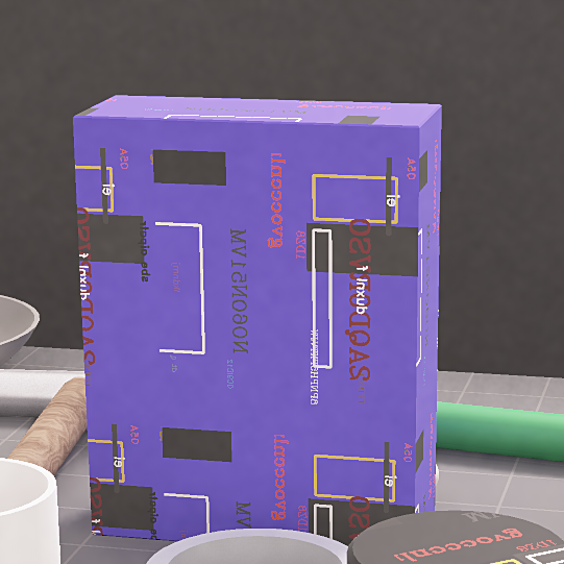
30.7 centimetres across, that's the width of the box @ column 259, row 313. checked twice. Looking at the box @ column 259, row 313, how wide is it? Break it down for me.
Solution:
Actual size = 30.7 cm (given)
Answer: 30.7 cm
